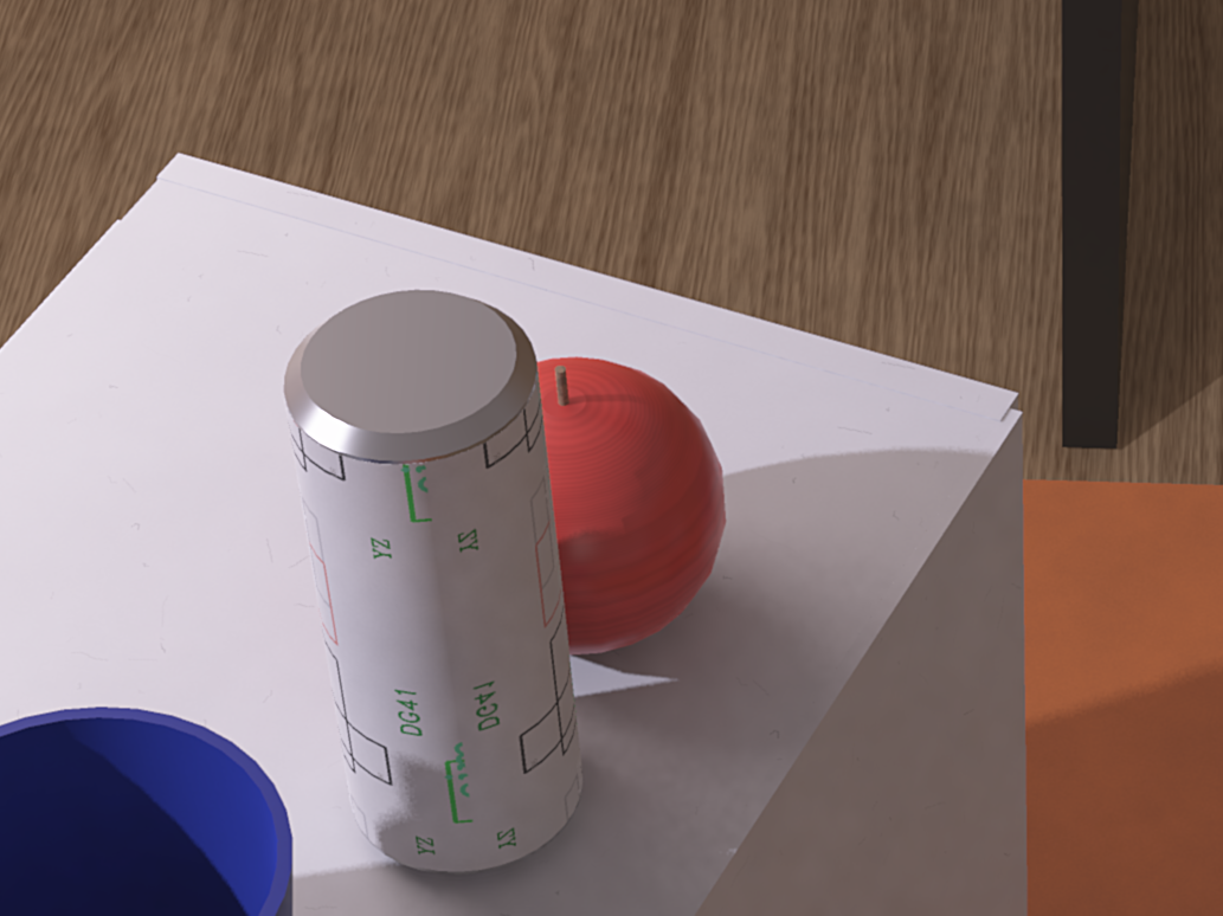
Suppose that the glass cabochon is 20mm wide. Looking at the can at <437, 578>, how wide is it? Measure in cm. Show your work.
Depth: about 93.4 cm
Edges: (317, 595), (559, 568)
Apparent size = sqrt((559 - 317)^2 + (595 - 568)^2) = 244 px
Focal length: about 4370 px
Real size = depth * apparent size / focal length = 93.4 * 244 / 4370 = 5.2 cm
